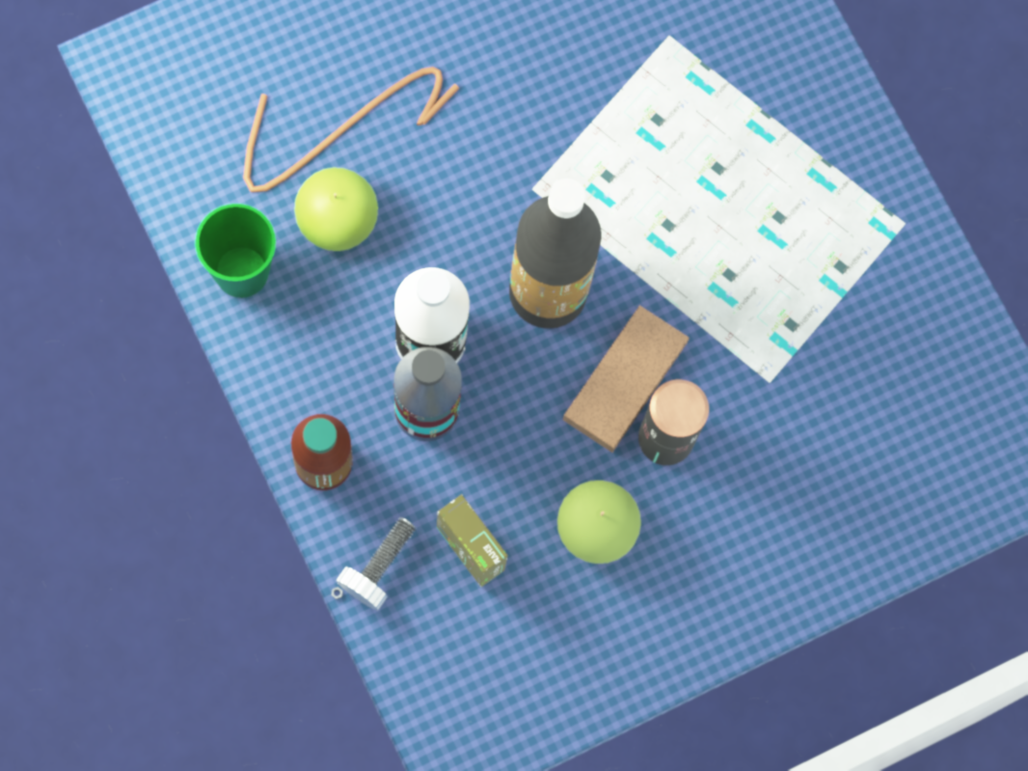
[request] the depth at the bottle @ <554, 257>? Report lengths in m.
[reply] About 2.37 meters.
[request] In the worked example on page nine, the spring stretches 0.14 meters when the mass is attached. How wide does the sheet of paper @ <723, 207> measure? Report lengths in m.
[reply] That'd be about 0.21 meters.
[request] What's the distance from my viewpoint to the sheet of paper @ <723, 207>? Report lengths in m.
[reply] It's 2.6 meters away.
